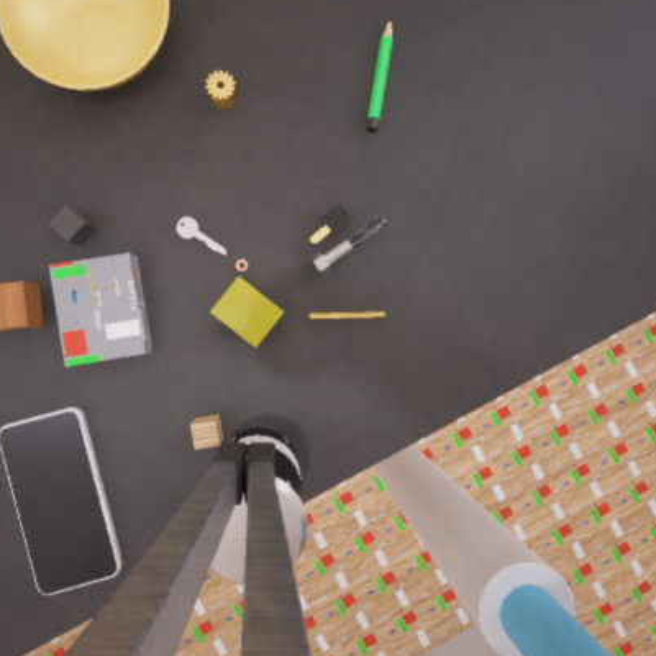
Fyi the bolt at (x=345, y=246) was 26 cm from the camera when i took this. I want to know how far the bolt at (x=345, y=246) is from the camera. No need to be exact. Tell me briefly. The scene depth at the bolt at (x=345, y=246) is 26 cm.
